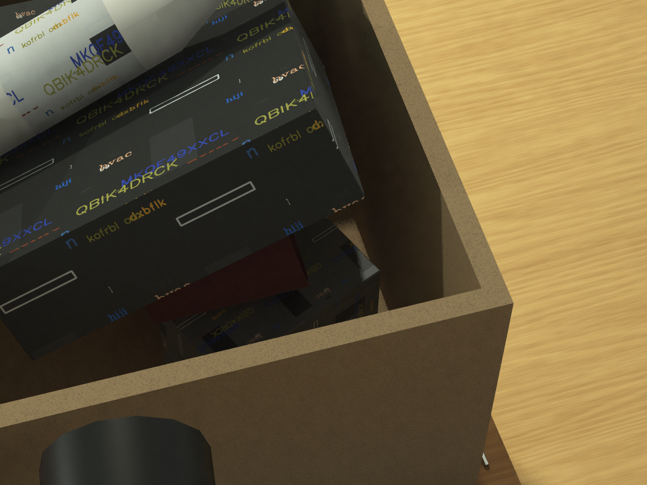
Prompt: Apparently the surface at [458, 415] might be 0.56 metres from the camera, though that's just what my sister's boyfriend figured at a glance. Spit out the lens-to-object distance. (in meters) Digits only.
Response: 0.907

